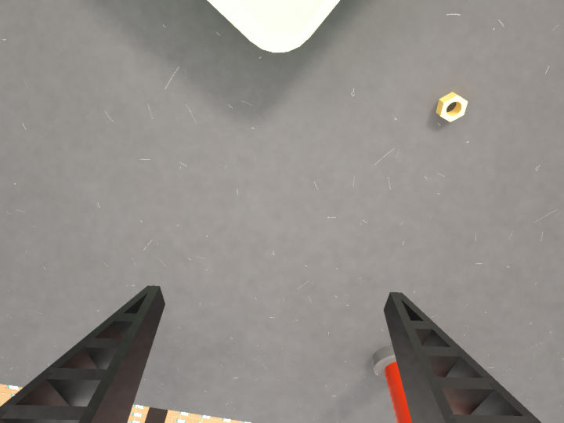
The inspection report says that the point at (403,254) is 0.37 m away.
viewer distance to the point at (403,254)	0.37 m
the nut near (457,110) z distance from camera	0.26 m
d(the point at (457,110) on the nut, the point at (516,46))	0.057 m
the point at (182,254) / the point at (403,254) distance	0.268 m
